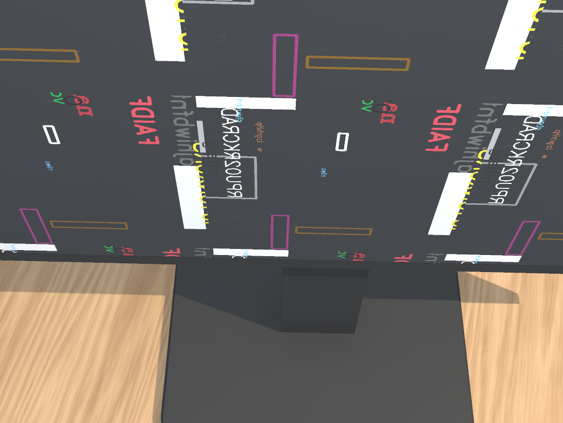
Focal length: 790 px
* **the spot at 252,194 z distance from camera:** 41 centimeters
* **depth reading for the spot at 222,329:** 59 centimeters
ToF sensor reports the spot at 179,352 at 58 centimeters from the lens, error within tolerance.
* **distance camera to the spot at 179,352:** 58 centimeters
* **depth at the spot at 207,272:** 62 centimeters
